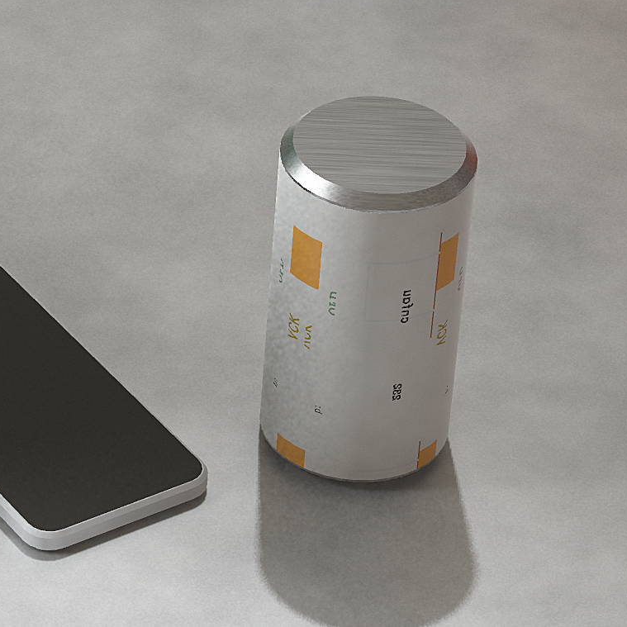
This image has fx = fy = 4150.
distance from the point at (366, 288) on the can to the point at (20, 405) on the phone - 0.14 m
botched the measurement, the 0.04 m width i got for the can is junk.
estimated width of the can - 0.06 m
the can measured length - 0.13 m
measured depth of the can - 1.38 m
